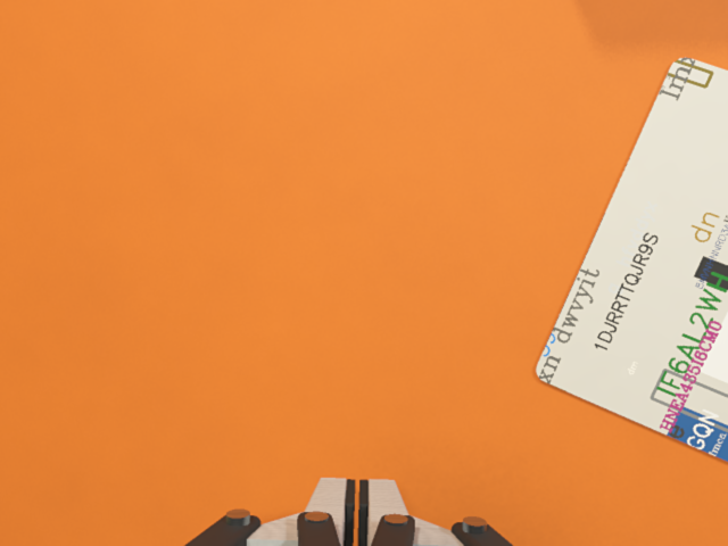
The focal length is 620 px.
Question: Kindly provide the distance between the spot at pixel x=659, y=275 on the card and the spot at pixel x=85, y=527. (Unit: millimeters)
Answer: ~178 mm

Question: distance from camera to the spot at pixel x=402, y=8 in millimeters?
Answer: ~163 mm

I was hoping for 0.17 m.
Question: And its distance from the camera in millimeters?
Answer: ~163 mm

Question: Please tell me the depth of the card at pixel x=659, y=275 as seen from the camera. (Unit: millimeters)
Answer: ~153 mm

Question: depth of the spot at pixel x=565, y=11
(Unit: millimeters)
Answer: ~155 mm

